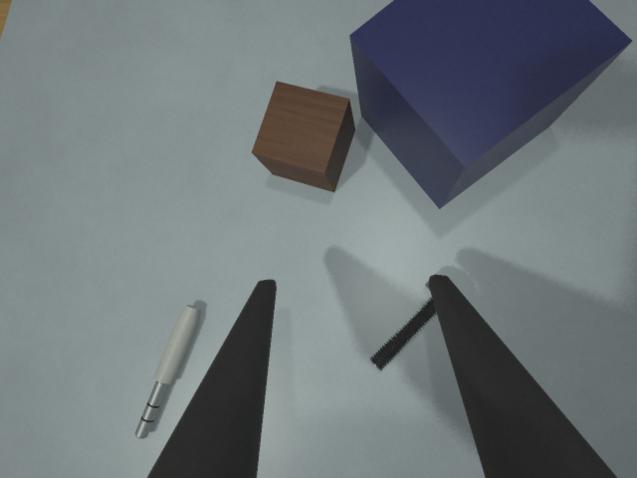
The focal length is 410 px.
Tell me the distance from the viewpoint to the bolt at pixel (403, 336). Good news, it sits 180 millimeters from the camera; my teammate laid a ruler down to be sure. 180 millimeters
